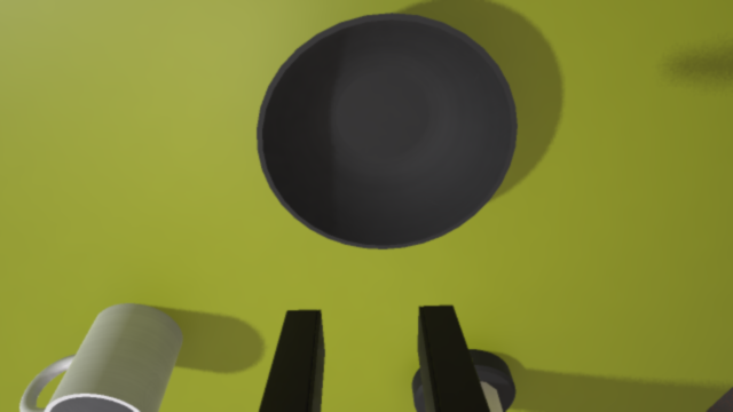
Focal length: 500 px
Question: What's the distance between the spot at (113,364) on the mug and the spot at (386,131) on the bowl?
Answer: 24.3 centimeters.

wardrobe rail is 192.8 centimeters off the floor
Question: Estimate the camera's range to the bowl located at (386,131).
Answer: 31 centimeters.

